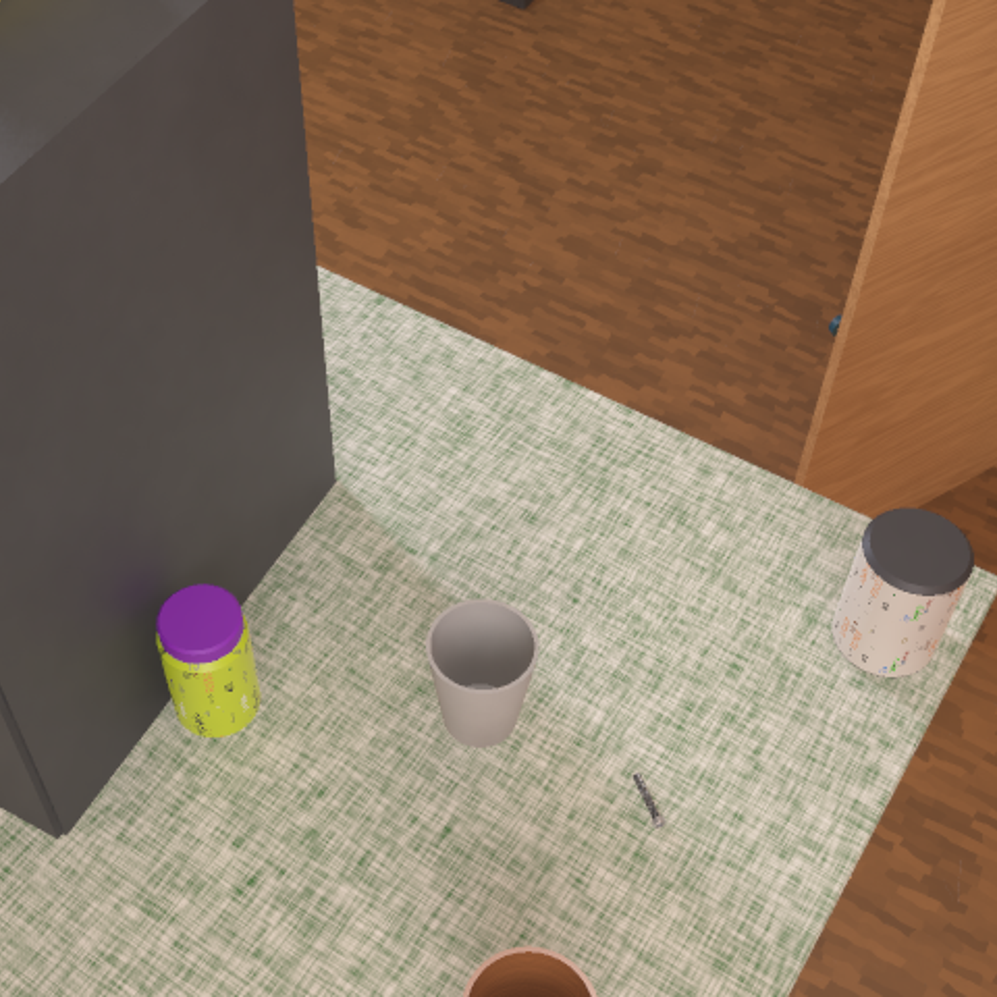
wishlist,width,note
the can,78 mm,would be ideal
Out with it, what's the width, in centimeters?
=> 7
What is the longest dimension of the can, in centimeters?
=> 12.5
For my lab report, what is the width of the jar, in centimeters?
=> 5.8
